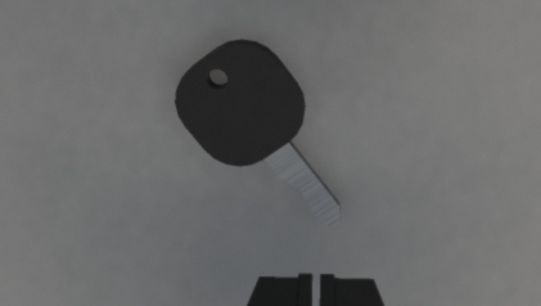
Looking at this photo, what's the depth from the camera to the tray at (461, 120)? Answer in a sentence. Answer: The camera sees the tray at (461, 120) at a depth of 6.1 in.
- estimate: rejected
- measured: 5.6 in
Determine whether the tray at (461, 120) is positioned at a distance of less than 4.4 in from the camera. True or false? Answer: False
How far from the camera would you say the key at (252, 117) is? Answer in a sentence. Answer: The range from the camera to the key at (252, 117) is 5.6 in.
